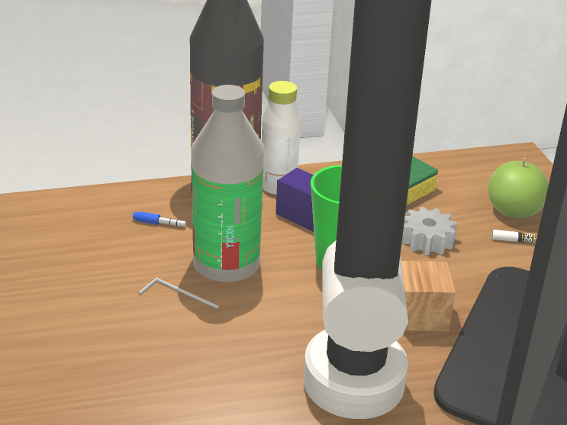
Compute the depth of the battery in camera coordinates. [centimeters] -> Approximately 103.1 cm.
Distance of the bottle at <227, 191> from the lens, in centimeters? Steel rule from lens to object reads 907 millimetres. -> According to the information above, 90.7 cm.
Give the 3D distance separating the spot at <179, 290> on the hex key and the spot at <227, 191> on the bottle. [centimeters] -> I get 11.5 cm.
